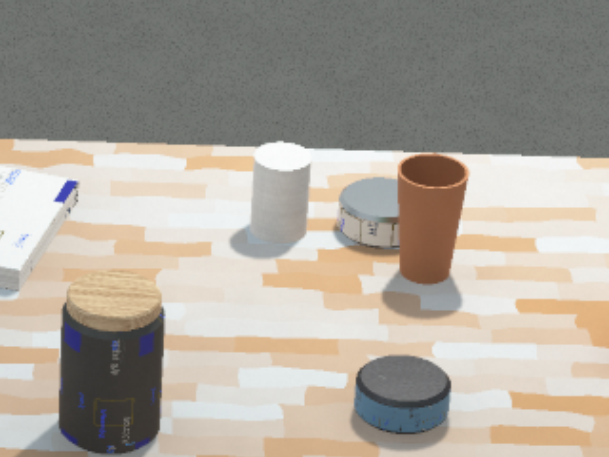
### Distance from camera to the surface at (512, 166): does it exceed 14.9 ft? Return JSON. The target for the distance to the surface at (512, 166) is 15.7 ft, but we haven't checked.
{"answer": false}

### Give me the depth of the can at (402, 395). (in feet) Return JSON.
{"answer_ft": 11.4}

